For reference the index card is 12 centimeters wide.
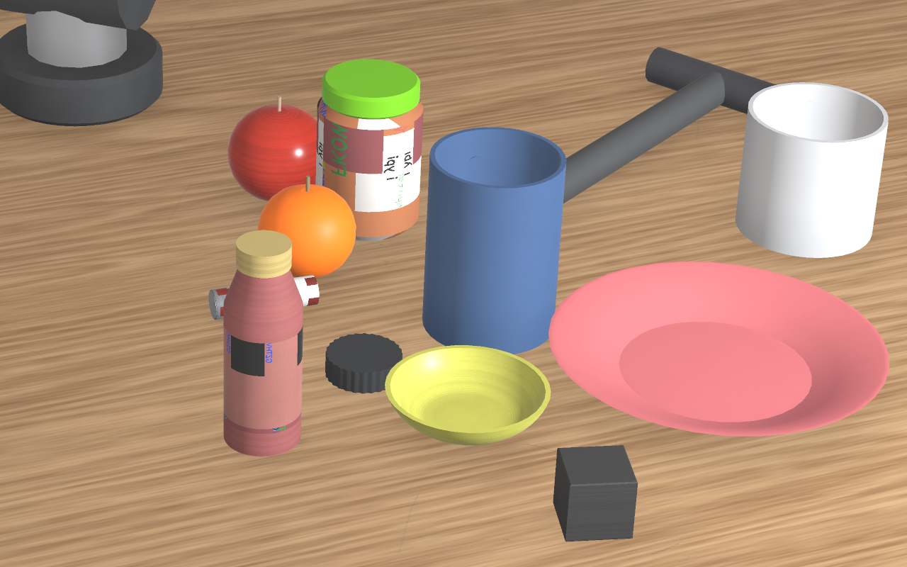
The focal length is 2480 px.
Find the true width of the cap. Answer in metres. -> About 0.04 metres.
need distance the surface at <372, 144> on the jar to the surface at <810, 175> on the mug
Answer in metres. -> Around 0.28 metres.
